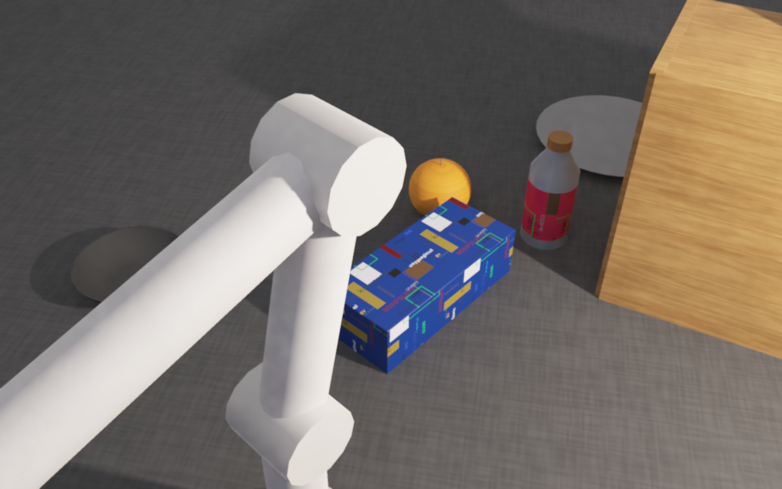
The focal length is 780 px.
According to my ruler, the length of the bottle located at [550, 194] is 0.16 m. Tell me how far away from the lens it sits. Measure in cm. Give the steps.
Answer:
Real size = 16.0 cm (given)
Edges: (539, 248), (563, 130)
Apparent size = √((563 - 539)² + (248 - 130)²) = 120 px
Distance = focal length · real size / apparent size = 780 · 16.0 / 120 = 104.0 cm
